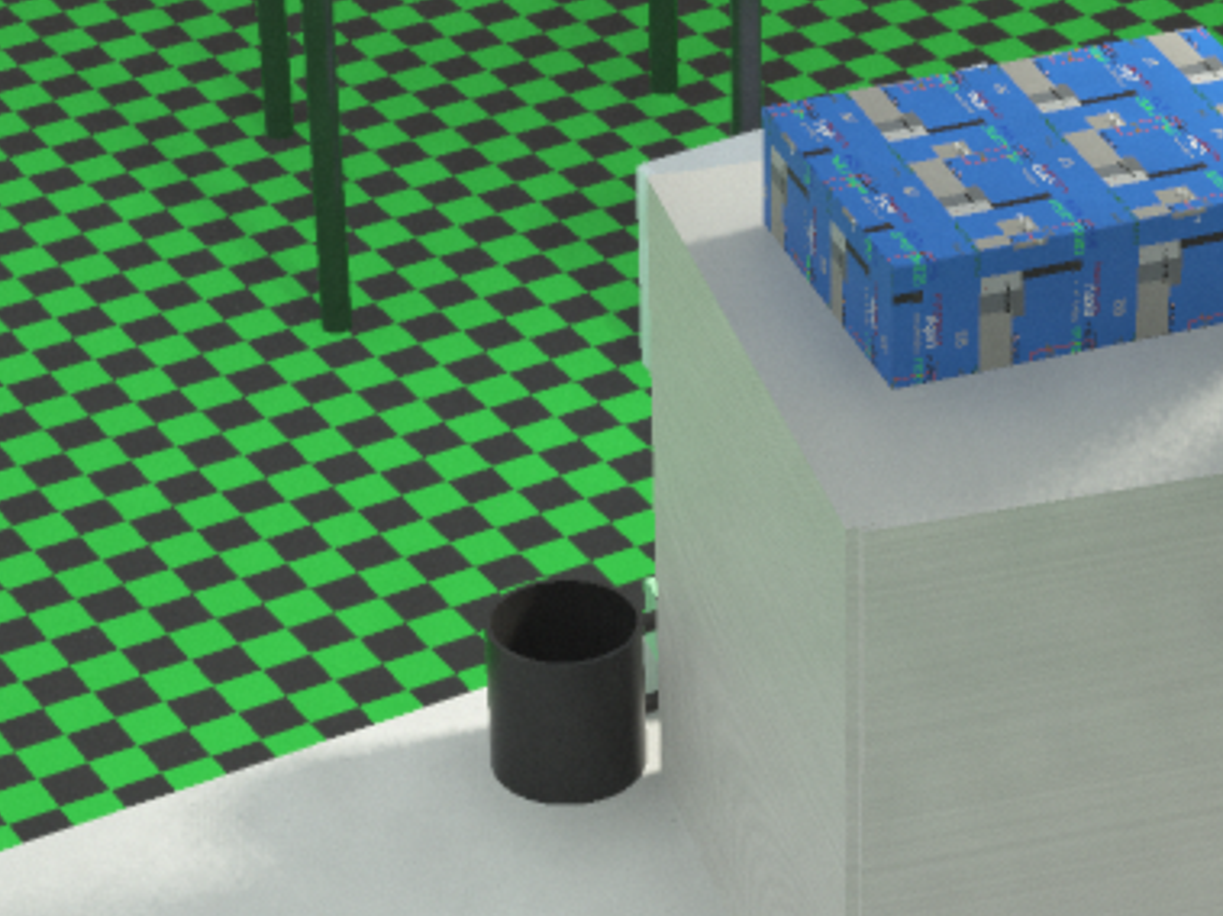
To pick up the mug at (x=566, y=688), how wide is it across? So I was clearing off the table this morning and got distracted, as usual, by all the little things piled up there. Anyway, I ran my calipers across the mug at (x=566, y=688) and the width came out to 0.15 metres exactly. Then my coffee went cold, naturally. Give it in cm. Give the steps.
True span = 15.0 cm (from the question)
There's nothing to calculate: the width is 15.0 cm.
